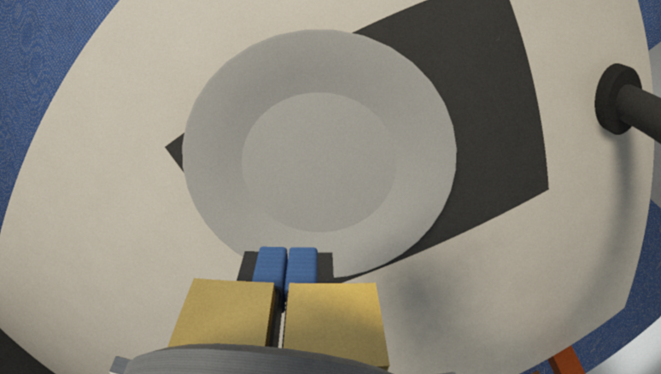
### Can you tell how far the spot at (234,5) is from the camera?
223 millimetres

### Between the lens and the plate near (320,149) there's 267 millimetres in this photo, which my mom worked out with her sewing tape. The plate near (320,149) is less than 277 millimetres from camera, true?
yes

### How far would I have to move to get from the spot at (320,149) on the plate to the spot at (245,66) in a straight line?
97 millimetres

